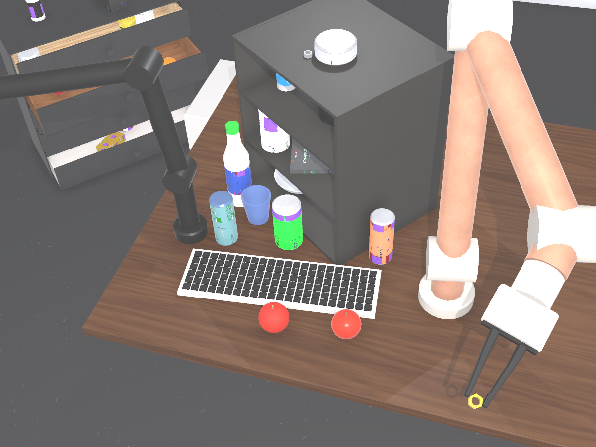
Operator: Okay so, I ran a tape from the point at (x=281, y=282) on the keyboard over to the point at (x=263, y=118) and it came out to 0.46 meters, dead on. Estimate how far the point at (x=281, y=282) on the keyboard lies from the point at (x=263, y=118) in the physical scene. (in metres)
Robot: 0.46 meters
